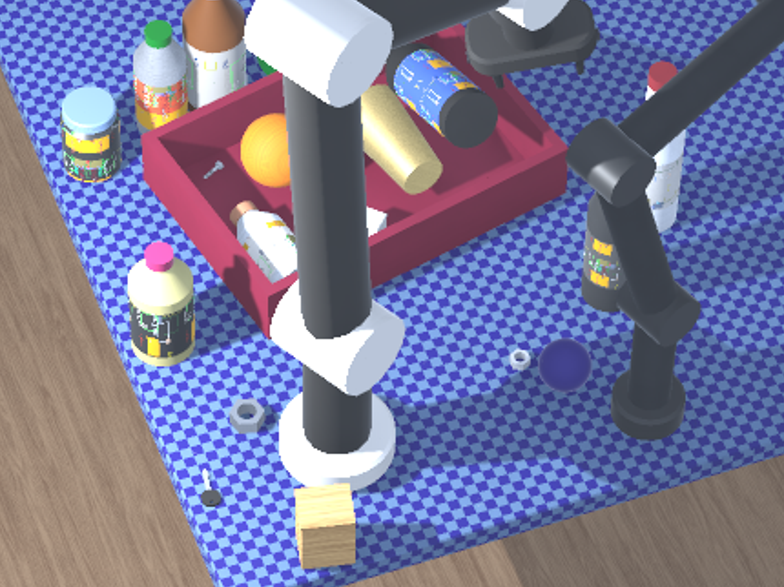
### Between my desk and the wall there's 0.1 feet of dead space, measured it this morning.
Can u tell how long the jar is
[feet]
0.3

